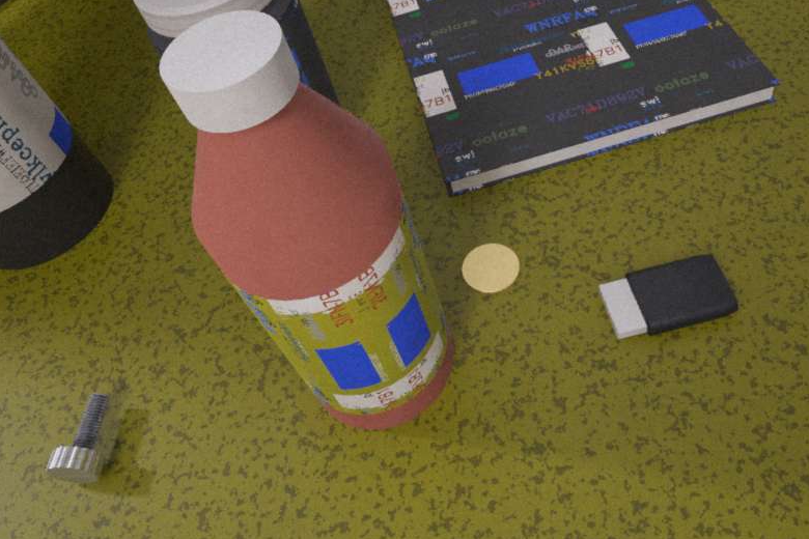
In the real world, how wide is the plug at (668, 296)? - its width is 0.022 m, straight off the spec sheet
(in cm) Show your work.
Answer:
True span ~ 2.2 cm (from the question)
There's nothing to calculate: the width is 2.2 cm.
